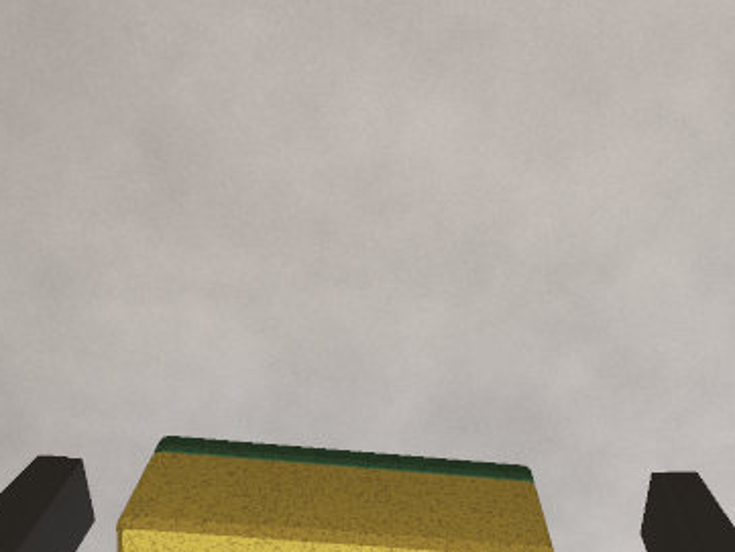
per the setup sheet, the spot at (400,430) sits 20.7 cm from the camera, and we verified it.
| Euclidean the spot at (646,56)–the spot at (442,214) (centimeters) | 6.3 |
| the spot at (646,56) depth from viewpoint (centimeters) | 16.4 |
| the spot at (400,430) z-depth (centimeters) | 20.7 |
